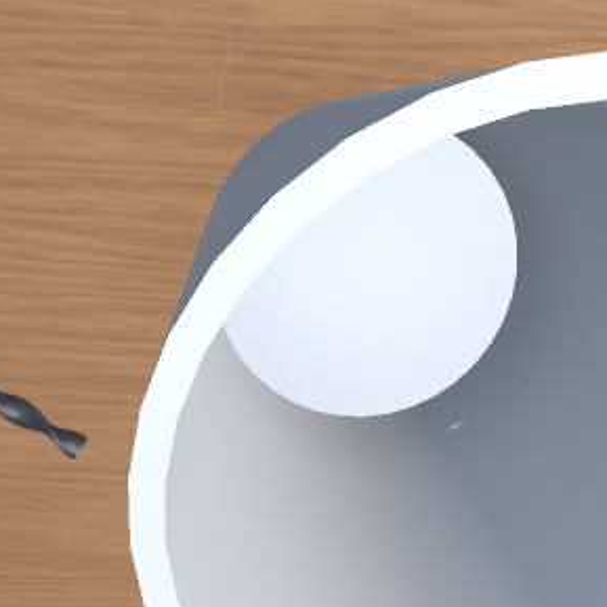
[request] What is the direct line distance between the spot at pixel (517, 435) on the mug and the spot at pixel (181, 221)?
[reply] 0.084 meters
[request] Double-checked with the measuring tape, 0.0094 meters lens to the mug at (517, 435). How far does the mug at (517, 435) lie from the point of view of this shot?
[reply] That 0.0094 meters doesn't fit this picture. I'd estimate 0.134 meters.
